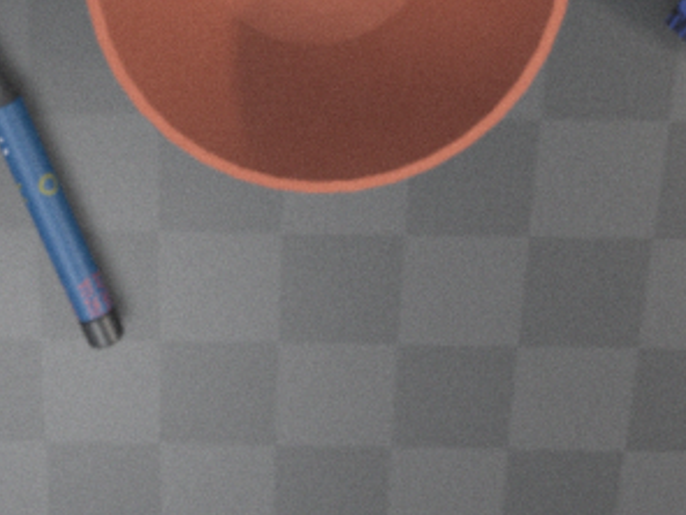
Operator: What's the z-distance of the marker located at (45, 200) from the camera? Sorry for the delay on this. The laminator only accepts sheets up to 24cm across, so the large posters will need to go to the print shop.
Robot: 39.5cm.
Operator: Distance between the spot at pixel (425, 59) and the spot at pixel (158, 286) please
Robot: 11cm.
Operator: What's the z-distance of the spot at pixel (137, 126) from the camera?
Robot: 40cm.
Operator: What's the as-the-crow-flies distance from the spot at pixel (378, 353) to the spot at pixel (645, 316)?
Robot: 8.3cm.
